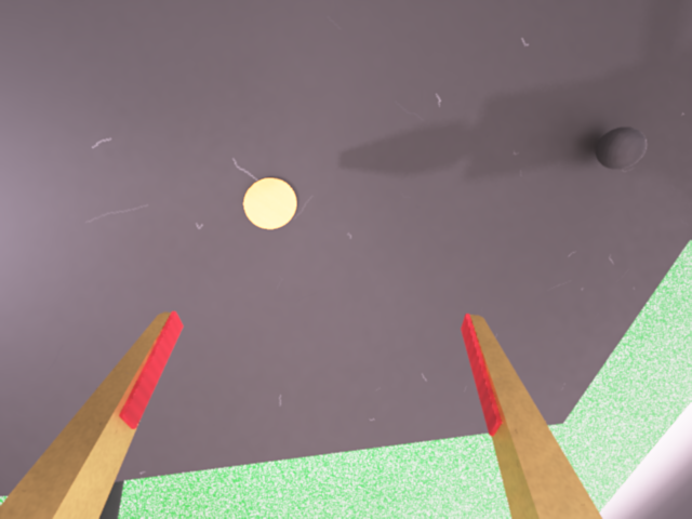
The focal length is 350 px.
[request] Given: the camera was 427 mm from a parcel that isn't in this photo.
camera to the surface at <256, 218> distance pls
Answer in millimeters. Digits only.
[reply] 167
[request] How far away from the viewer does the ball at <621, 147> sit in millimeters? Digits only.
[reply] 211
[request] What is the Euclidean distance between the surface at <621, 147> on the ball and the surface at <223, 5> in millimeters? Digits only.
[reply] 226
